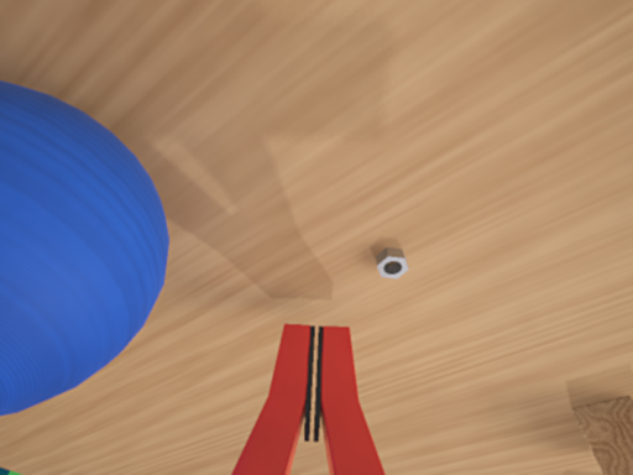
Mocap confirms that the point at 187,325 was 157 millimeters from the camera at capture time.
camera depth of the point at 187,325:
157 millimeters
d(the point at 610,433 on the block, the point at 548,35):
184 millimeters
